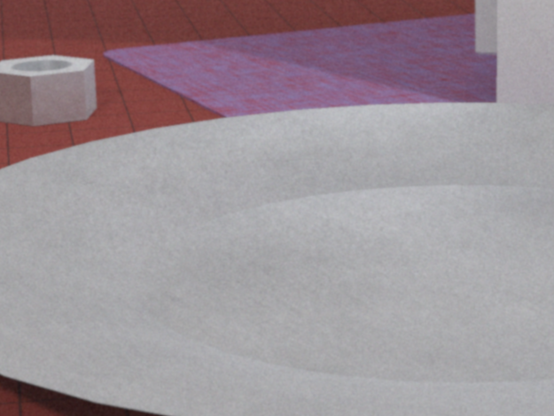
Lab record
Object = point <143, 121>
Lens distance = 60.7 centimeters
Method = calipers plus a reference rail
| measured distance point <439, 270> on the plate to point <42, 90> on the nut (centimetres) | 22.1 |
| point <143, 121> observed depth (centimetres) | 60.7 |
